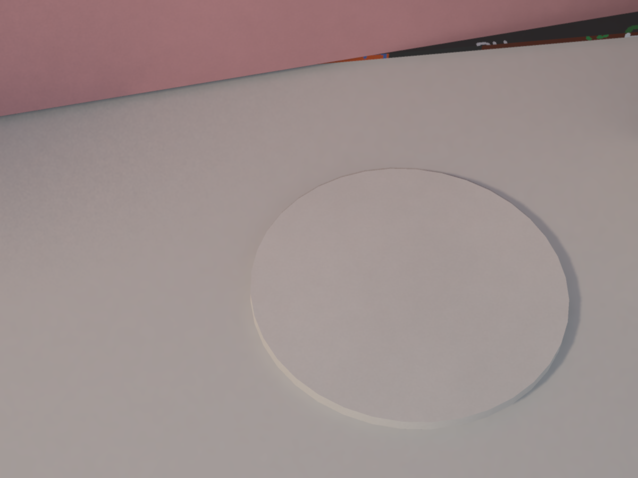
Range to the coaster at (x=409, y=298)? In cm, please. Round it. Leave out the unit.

40

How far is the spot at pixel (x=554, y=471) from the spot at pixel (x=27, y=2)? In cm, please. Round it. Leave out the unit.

22

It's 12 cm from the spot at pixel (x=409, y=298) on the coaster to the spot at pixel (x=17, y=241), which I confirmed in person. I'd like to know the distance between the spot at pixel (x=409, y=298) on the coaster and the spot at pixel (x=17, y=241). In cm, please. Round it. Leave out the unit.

12

